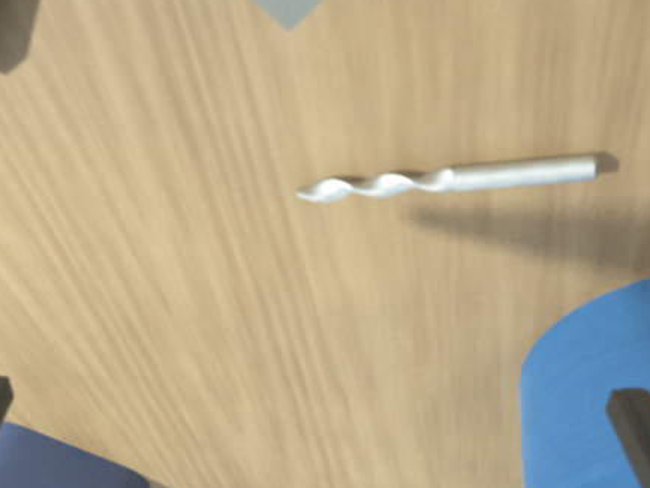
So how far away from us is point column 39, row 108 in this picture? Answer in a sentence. Point column 39, row 108 sits 0.169 m from the camera.
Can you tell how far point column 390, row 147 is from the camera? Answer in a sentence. Point column 390, row 147 is at a depth of 0.162 m.
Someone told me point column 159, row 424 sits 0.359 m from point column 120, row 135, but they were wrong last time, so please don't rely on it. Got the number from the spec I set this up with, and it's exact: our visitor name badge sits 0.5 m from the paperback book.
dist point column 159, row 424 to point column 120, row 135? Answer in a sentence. Taking depth into account, point column 159, row 424 and point column 120, row 135 are 0.151 m apart.
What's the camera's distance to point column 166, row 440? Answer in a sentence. The distance between the lens and point column 166, row 440 is 0.294 m.
